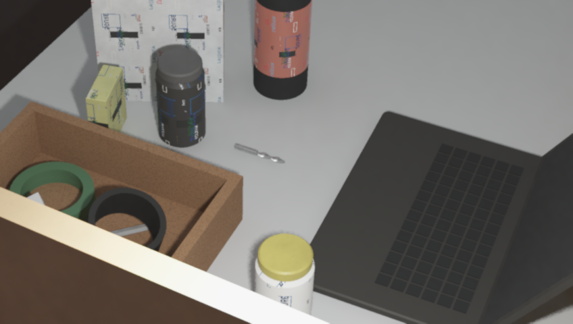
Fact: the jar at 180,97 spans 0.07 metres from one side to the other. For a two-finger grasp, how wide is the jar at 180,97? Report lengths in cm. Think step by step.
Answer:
True size = 7.0 cm (given)
So the width is 7.0 cm.
